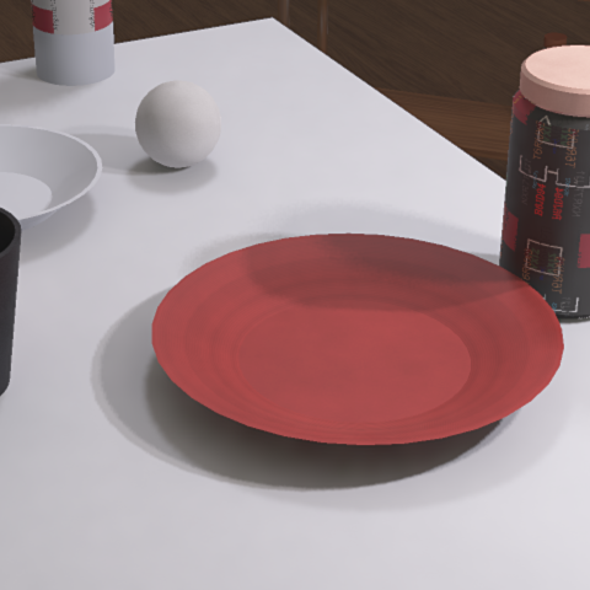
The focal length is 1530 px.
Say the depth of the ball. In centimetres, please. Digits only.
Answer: 97.8
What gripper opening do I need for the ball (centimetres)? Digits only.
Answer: 5.5
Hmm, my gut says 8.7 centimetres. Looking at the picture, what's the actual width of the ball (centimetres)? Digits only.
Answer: 5.5
